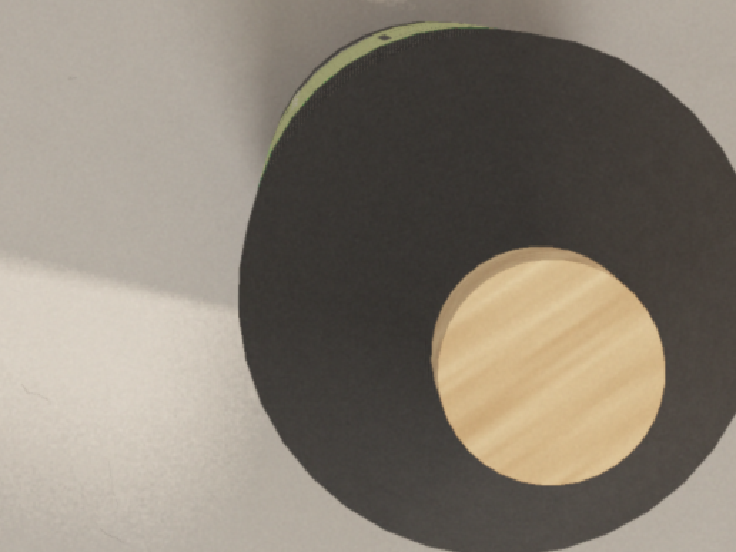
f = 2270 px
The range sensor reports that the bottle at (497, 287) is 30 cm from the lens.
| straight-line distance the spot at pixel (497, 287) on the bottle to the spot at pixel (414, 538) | 9.3 cm |
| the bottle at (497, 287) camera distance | 30 cm |
